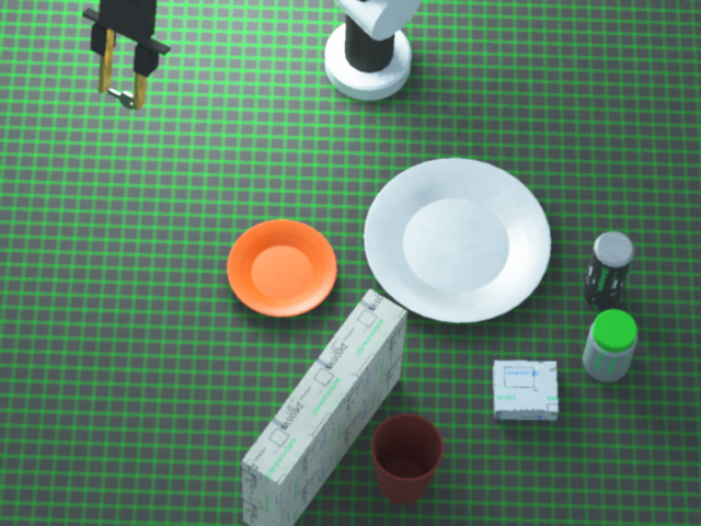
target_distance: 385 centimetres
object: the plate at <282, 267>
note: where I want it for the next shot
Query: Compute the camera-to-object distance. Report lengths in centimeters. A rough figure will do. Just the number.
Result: 317
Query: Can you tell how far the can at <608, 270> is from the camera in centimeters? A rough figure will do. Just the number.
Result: 306
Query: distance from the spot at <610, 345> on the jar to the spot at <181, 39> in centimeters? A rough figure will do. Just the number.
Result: 79
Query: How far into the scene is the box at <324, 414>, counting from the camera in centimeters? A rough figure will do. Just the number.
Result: 286
